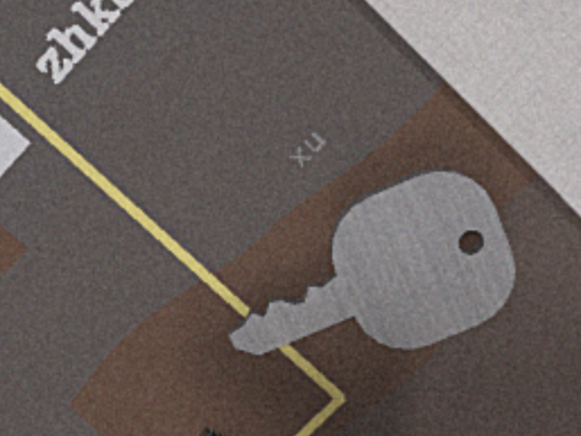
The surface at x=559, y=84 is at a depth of 111 cm.
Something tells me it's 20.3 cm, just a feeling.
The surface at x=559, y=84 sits 111 cm from the camera.
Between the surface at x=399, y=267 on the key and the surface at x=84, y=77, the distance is 5.7 cm.
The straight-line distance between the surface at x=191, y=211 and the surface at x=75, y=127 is 2.2 cm.
